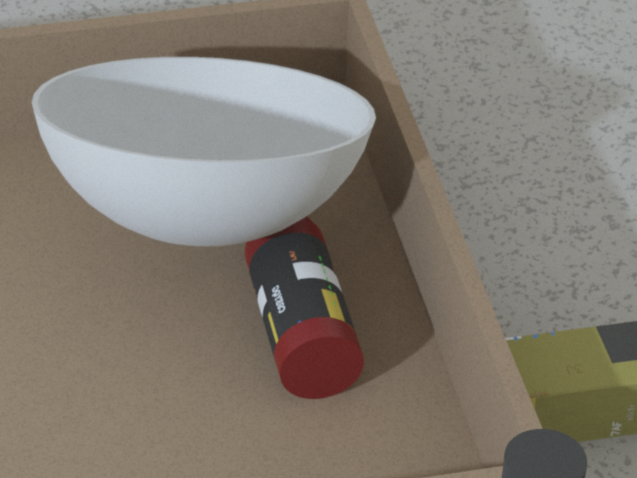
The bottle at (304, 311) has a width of 0.044 metres.
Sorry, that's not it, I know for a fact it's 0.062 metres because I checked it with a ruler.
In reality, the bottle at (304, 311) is 0.062 metres wide.
